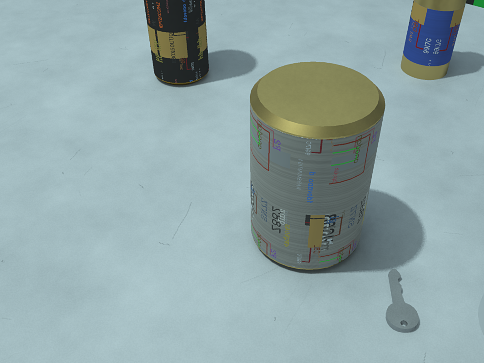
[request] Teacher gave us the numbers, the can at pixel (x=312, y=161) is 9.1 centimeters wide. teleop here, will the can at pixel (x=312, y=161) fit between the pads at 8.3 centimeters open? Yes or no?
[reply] no
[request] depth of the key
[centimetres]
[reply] 40.3 centimeters.
